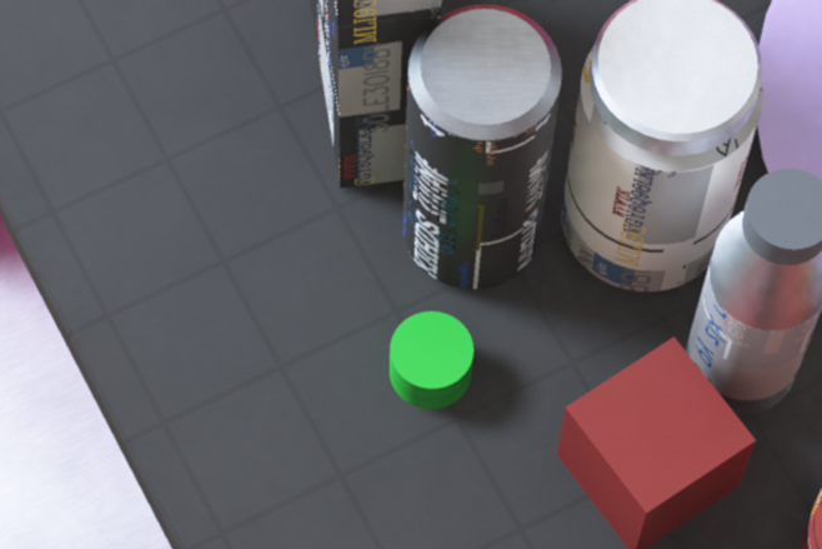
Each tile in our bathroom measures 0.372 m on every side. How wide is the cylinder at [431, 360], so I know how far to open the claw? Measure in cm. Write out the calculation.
Depth ≈ 104.1 cm
Edges: (390, 360), (471, 360)
Span in pixels = 471 - 390 = 81 px
Focal length ≈ 2790 px
Physical span = depth × span in pixels / focal length = 104.1 × 81 / 2790 = 3.0 cm
